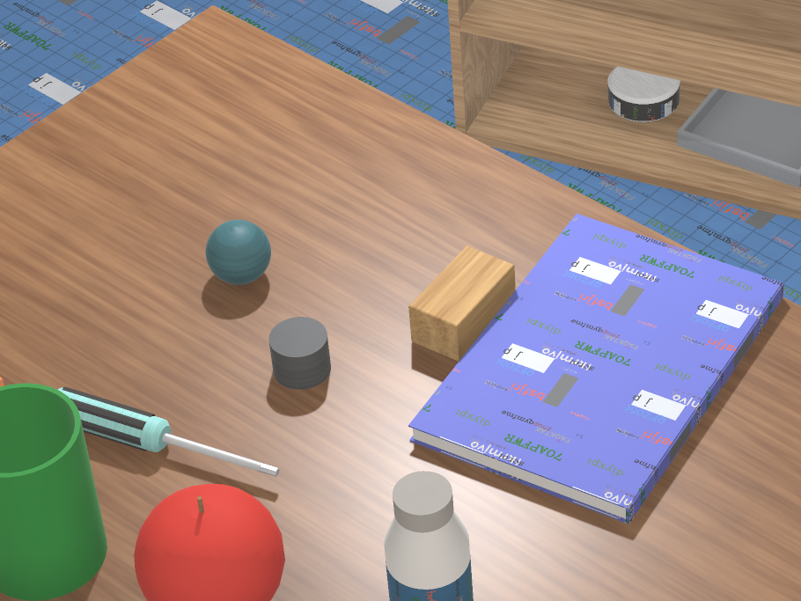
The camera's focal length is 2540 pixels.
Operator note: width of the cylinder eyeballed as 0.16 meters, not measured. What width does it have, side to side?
It's about 0.03 meters across.
